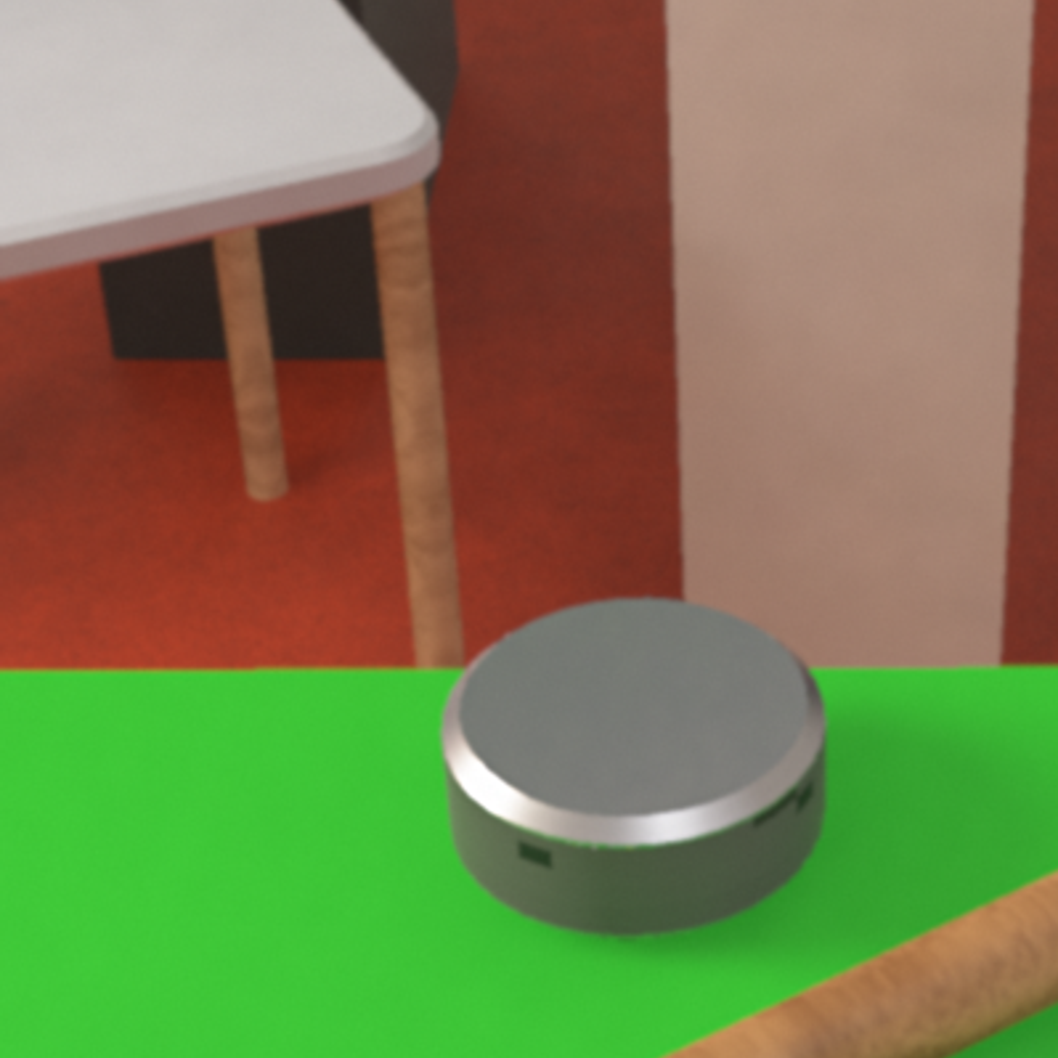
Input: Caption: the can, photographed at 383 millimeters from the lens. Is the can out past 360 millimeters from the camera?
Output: Yep.
